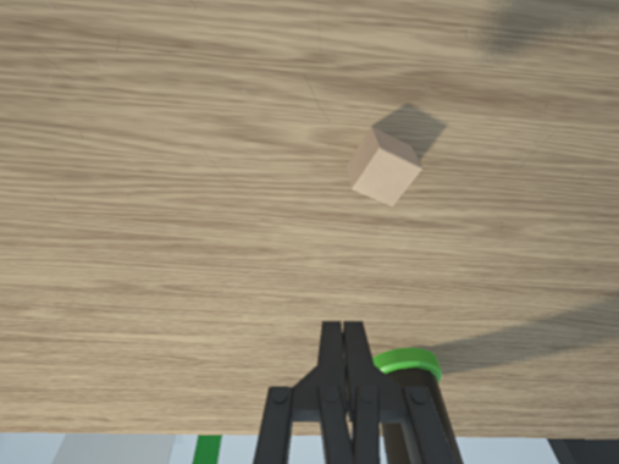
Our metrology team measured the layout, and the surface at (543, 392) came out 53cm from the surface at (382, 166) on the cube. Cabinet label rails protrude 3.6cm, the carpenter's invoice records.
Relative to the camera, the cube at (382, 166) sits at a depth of 21cm.
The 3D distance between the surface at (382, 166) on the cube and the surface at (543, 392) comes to 53cm.
